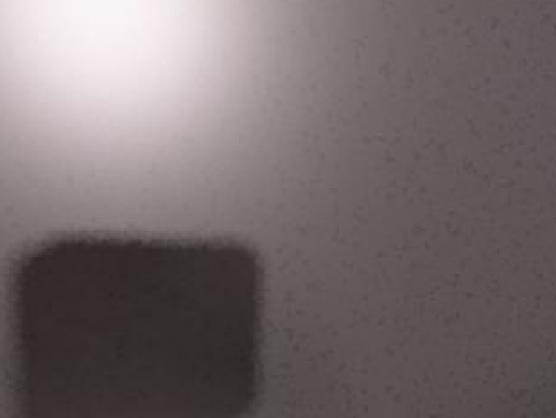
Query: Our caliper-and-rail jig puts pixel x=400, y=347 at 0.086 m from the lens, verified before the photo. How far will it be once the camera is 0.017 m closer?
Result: 0.069 m
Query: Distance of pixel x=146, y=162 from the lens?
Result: ~0.073 m
